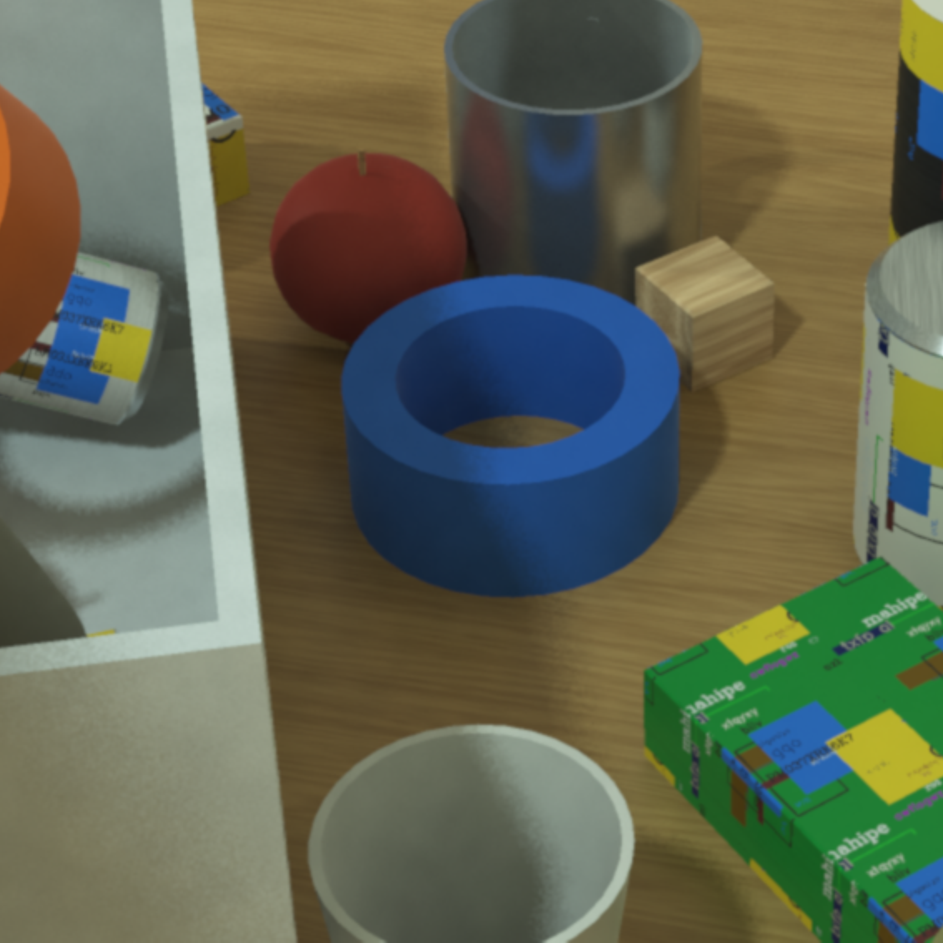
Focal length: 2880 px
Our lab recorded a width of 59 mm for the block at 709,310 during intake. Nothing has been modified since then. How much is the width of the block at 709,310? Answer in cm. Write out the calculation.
Real size = 5.9 cm (as stated)
So the width is 5.9 cm.
